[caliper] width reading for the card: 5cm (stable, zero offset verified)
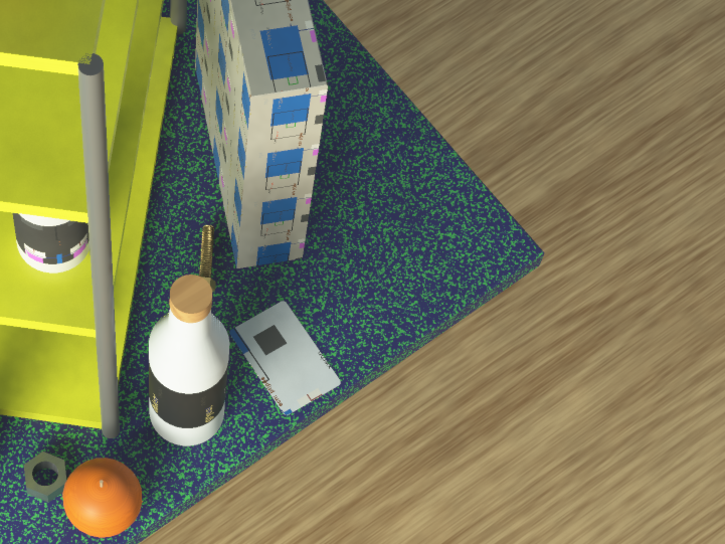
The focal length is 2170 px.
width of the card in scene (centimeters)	5
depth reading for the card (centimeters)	165
